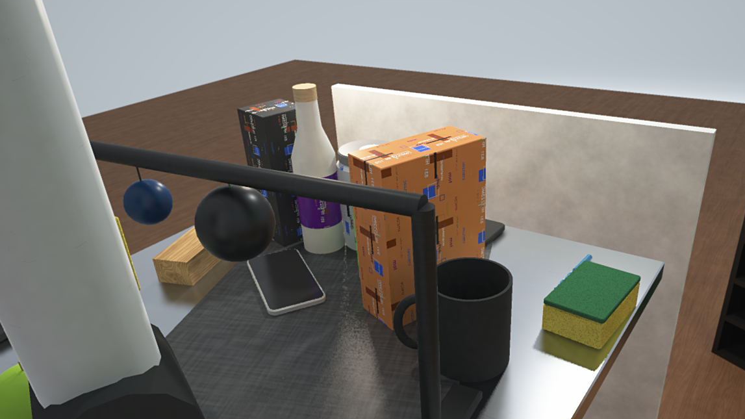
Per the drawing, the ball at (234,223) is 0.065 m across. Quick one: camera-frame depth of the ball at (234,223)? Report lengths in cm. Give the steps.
Real size ≈ 6.5 cm (given)
Opposite edges: (194, 216), (274, 230)
Apparent size = sqrt((274 - 194)^2 + (230 - 216)^2) = 81 px
Focal length ≈ 600 px
Distance = focal length * real size / apparent size = 600 * 6.5 / 81 = 48.1 cm
